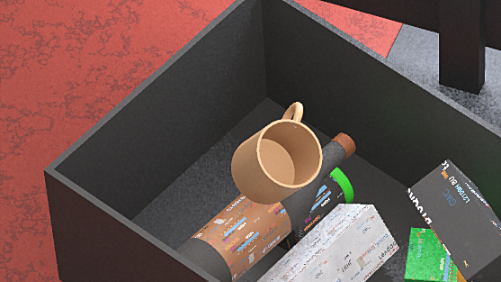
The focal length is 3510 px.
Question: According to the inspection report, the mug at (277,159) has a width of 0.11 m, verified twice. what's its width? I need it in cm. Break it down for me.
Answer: Actual size ≈ 11.0 cm (your figure)
So the width is 11.0 cm.
